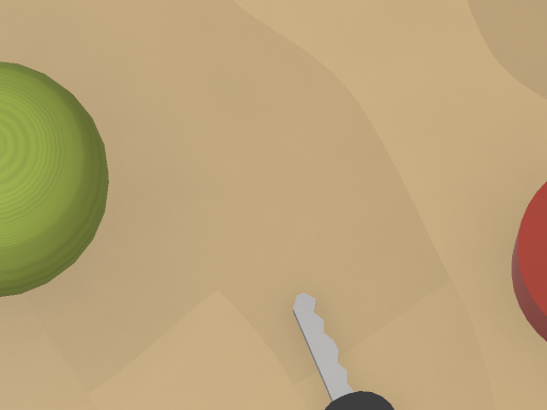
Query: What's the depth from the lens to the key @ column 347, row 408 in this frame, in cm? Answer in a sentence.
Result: Its depth is about 113.8 cm.
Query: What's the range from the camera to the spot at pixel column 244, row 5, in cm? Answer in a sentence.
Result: I'd estimate 117.6 cm.
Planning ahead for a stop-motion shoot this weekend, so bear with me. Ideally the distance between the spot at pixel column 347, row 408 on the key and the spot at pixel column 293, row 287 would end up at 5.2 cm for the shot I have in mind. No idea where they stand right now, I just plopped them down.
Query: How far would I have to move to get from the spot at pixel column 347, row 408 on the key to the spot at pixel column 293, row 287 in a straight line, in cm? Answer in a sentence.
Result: It's about 3.7 cm.
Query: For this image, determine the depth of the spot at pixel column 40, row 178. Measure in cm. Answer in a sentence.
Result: Its depth is about 110.2 cm.
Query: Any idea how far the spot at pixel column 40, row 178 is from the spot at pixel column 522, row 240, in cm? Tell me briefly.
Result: Around 13 cm, point to point.
